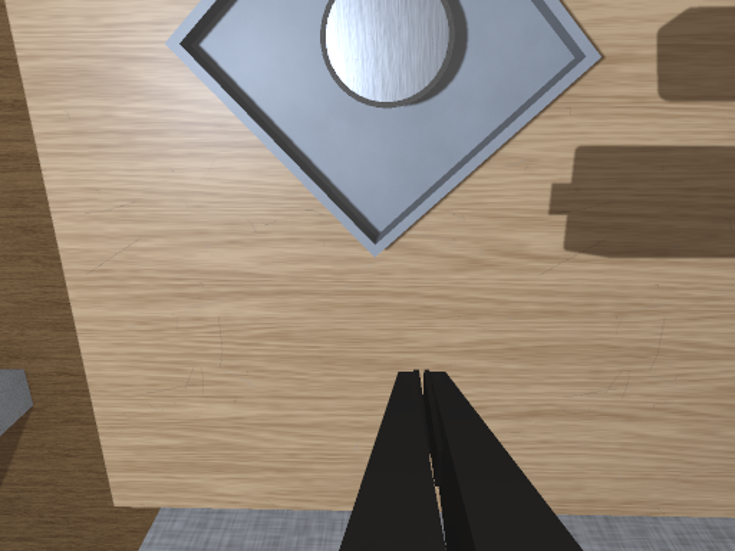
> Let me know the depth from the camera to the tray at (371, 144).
39.6 centimeters
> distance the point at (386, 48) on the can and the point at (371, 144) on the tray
7.3 centimeters
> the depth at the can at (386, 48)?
34.1 centimeters
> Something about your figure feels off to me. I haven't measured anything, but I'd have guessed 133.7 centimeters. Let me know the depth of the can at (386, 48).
34.1 centimeters
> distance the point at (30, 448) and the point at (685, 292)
181.4 centimeters
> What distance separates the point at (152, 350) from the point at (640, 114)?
42.7 centimeters
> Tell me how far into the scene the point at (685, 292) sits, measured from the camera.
43.1 centimeters
